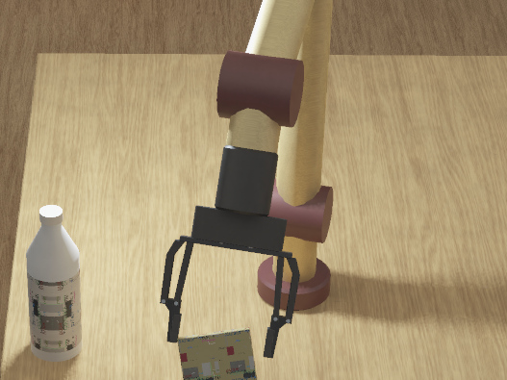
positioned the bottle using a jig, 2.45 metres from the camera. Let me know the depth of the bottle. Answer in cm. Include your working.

Depth ≈ 245.0 cm (as stated)
No estimate is needed, so the answer is 245.0 cm.
